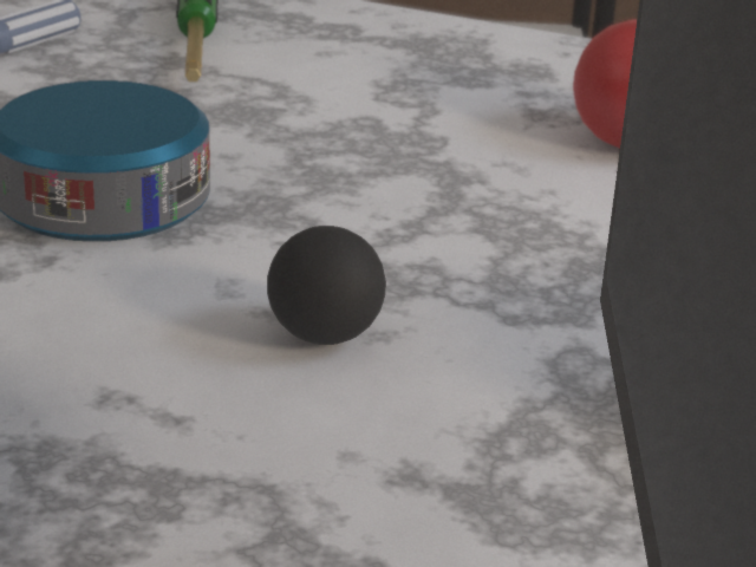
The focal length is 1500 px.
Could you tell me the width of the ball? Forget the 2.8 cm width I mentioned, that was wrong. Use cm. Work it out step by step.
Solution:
Depth ≈ 49.3 cm
Edge pixels: (267, 285), (385, 285)
Size in the image = 385 - 267 = 118 px
Physical size = depth * size in the image / focal length = 49.3 * 118 / 1500 = 3.9 cm
